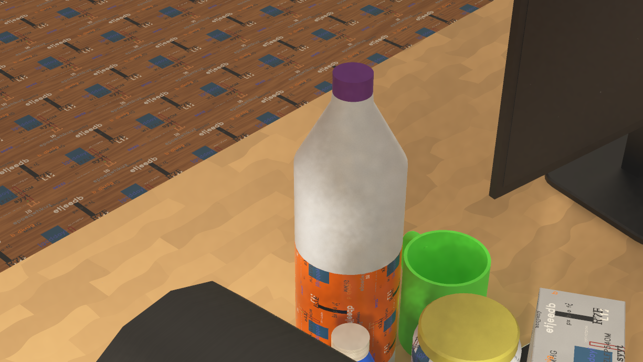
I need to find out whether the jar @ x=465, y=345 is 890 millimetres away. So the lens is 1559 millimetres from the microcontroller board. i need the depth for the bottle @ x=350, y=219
759 millimetres
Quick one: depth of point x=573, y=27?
911 millimetres
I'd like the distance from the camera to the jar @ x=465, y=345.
781 millimetres
